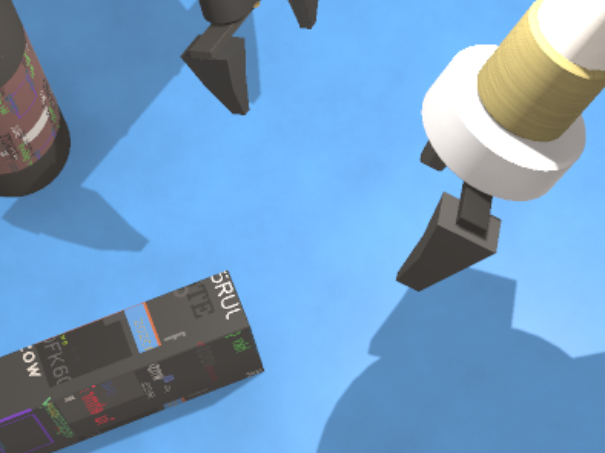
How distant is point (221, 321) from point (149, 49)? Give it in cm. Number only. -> 25.6
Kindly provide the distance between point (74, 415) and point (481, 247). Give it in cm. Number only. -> 35
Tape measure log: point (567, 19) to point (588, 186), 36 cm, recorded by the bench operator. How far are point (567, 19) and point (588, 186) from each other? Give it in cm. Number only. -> 36
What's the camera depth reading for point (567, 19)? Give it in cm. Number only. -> 85.8
